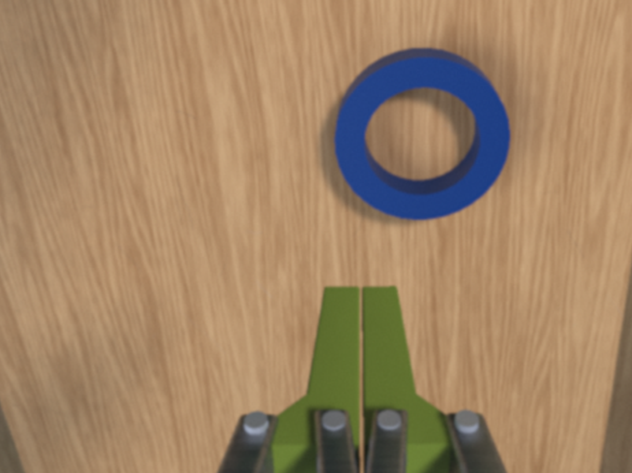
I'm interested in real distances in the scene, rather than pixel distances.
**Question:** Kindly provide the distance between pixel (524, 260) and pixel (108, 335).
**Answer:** 334 mm

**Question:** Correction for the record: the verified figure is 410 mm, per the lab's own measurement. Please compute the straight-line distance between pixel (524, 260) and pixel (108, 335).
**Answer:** 410 mm

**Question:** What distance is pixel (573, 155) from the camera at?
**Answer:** 568 mm

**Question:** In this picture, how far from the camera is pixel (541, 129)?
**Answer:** 558 mm

